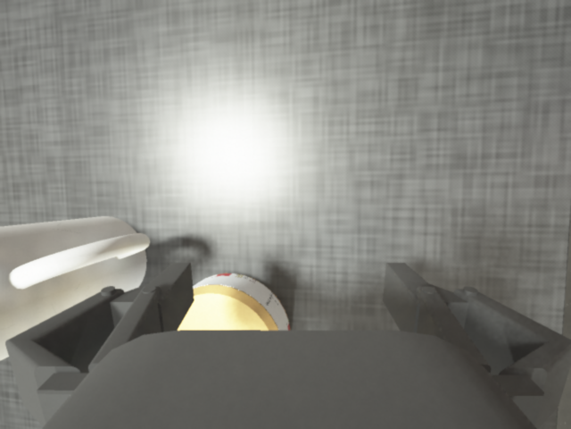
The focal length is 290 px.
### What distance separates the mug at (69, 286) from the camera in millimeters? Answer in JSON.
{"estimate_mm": 156}

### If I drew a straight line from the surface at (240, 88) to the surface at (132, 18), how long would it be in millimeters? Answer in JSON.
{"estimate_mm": 97}

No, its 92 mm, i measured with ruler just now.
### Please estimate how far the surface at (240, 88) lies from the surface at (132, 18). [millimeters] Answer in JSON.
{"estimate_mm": 92}

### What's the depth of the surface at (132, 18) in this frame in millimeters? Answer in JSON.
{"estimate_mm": 198}

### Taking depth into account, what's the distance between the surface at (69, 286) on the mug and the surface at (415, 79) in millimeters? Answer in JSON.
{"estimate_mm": 223}

